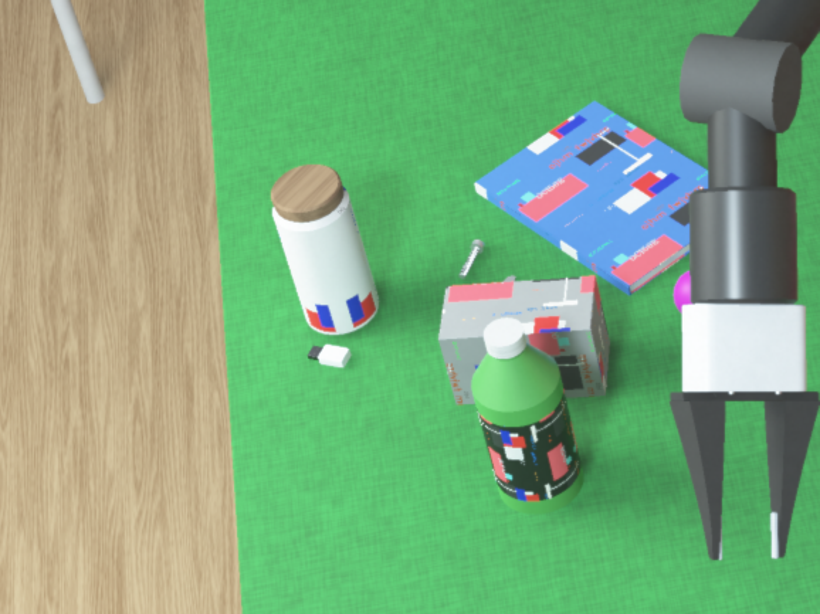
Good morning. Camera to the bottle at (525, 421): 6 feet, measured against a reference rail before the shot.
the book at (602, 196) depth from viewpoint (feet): 7
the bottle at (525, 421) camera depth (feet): 6
